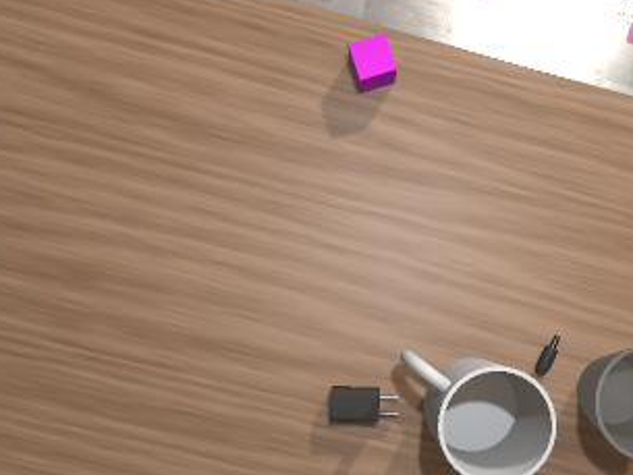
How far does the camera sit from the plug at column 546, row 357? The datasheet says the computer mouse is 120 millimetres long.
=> The plug at column 546, row 357 sits 509 millimetres from the camera.
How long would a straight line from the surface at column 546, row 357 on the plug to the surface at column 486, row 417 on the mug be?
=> Going straight from the surface at column 546, row 357 on the plug to the surface at column 486, row 417 on the mug covers 69 millimetres.
